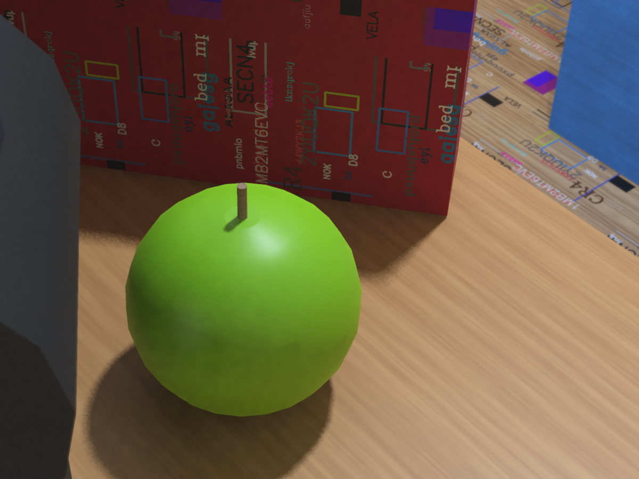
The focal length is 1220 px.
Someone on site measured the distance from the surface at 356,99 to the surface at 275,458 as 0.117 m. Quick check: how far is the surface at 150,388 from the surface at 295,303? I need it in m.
approximately 0.065 m
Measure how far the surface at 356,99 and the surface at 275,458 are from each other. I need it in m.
0.117 m
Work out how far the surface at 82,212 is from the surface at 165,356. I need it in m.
approximately 0.107 m
